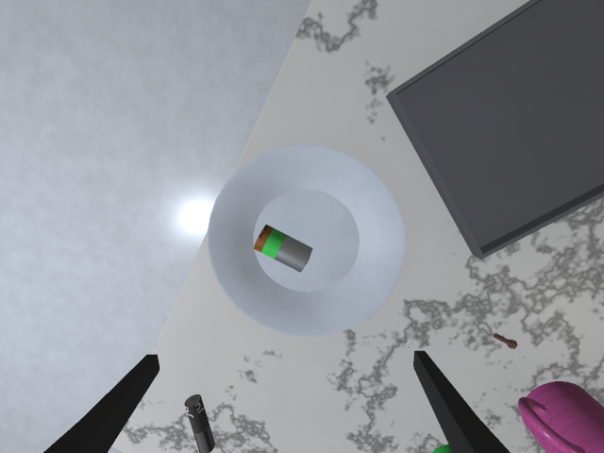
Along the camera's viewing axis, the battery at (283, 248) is 27cm out.
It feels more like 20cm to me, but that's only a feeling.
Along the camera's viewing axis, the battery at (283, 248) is 27cm out.
